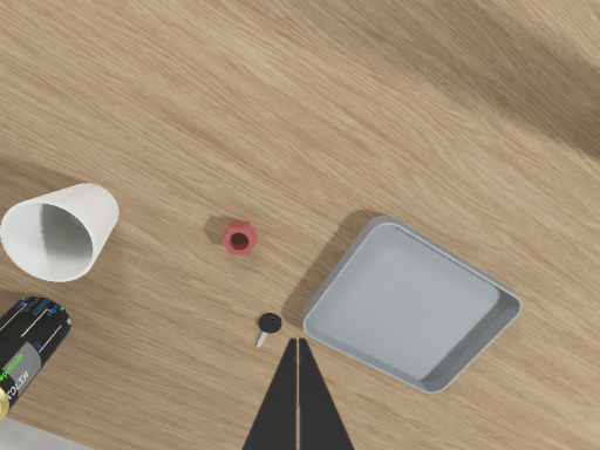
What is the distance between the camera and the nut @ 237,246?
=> 16.6 inches.
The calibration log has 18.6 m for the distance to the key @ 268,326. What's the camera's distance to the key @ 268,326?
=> 18.6 m can't be right. It looks like about 18.6 inches.
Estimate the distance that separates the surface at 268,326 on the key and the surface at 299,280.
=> About 2.8 inches.
